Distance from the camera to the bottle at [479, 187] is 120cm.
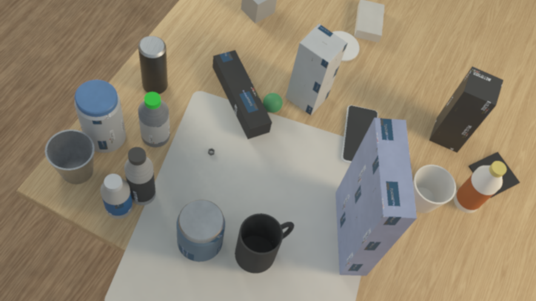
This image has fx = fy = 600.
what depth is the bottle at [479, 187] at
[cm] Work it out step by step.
Depth = 120.0 cm, as given
So the depth is 120.0 cm.
